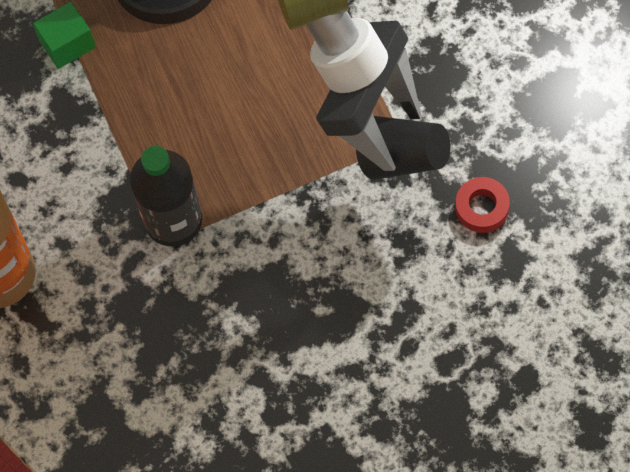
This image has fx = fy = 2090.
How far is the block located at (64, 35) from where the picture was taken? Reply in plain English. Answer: Roughly 248cm.
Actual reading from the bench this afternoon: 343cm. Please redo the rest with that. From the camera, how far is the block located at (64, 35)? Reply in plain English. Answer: 343cm.
